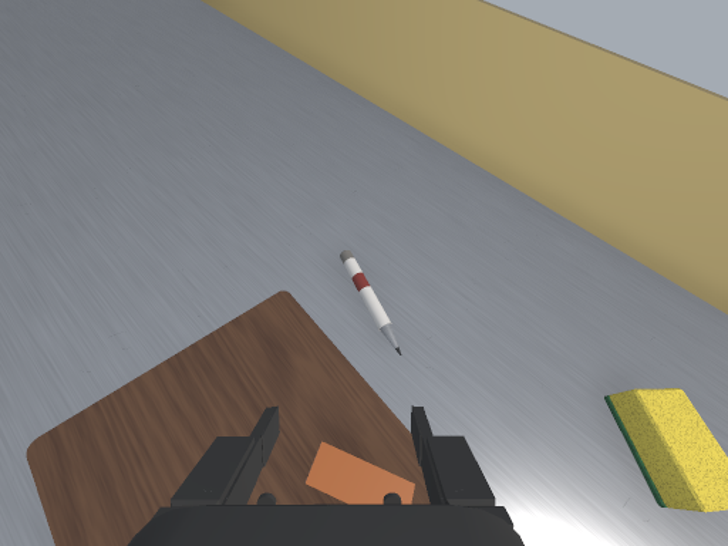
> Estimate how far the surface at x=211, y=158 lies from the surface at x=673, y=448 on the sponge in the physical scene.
654 mm.
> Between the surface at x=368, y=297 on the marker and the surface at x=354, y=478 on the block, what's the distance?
169 mm.
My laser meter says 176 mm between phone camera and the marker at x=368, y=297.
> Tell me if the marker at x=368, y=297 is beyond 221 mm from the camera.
Nope.
